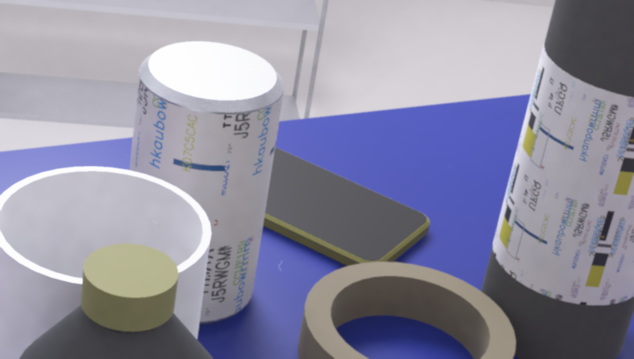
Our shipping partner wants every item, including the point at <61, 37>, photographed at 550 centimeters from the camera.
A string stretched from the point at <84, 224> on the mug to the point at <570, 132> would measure 21.9 centimeters.
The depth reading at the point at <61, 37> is 274.7 centimeters.
